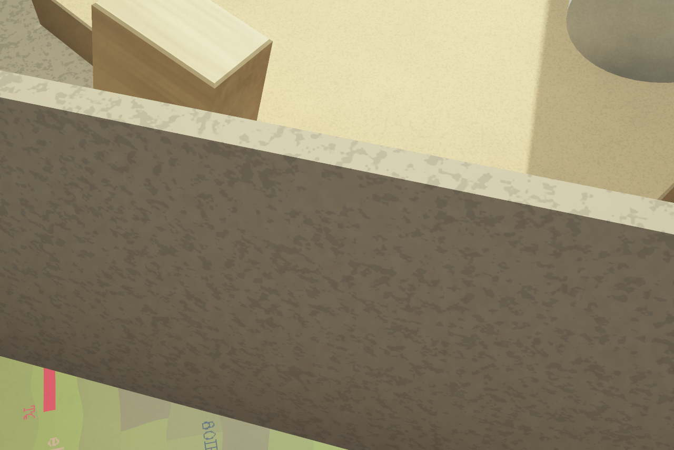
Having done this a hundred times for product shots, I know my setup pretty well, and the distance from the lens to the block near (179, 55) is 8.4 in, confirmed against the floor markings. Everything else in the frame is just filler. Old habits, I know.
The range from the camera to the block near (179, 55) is 8.4 in.
